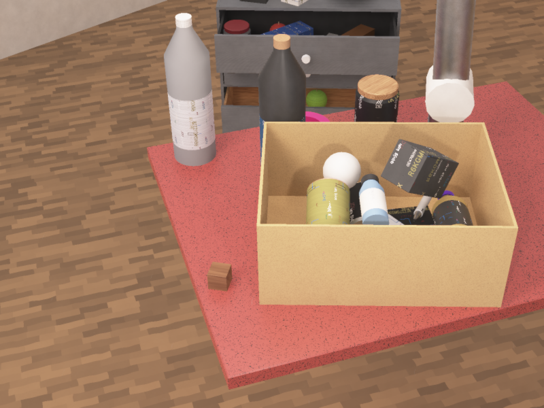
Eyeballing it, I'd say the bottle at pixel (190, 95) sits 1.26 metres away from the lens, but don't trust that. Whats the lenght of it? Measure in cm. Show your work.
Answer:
Depth ≈ 160.7 cm
Edges: (182, 13), (197, 165)
Size in pixels = √((197 - 182)² + (165 - 13)²) = 153 px
Focal length ≈ 820 px
Actual size = depth × size in pixels / focal length = 160.7 × 153 / 820 = 30.0 cm
